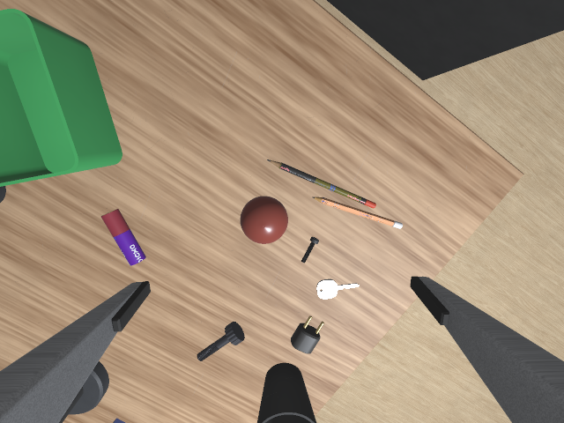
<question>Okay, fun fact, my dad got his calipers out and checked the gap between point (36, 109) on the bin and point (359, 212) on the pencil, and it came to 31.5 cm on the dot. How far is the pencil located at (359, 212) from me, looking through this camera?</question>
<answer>31 cm</answer>
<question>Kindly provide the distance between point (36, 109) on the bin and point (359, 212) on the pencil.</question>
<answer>31.5 cm</answer>
